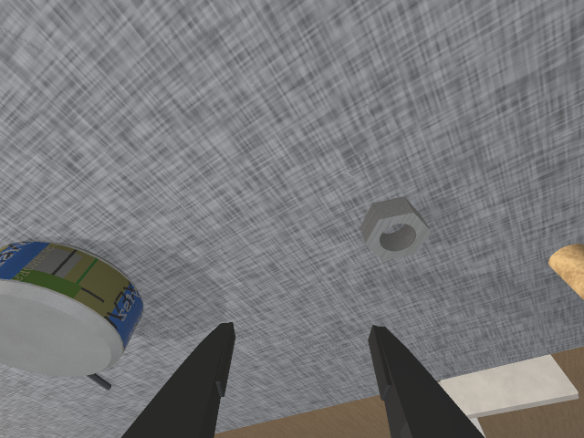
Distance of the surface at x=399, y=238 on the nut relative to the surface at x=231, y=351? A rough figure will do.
9 centimeters

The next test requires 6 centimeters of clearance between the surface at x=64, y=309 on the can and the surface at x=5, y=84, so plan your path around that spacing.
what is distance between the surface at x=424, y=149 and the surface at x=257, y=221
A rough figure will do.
8 centimeters

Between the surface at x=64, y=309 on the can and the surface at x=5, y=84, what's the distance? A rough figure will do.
10 centimeters

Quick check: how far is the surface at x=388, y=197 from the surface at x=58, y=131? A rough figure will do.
15 centimeters

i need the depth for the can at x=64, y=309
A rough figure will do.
13 centimeters

